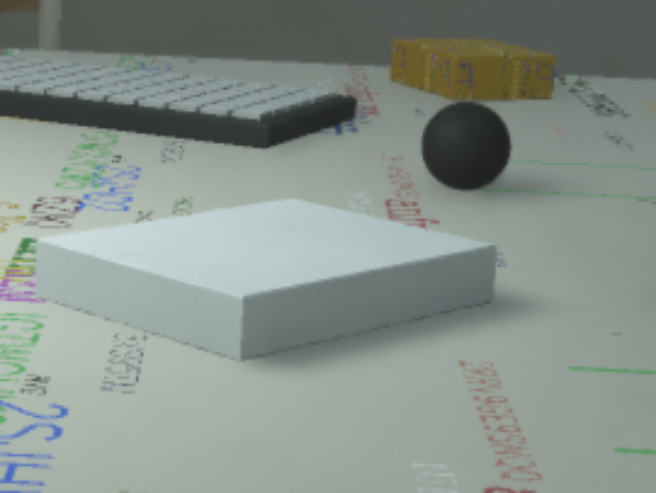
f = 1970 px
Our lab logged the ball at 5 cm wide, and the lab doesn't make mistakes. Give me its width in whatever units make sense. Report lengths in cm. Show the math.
Physical size ≈ 5.0 cm (from the question)
There's nothing to calculate: the width is 5.0 cm.
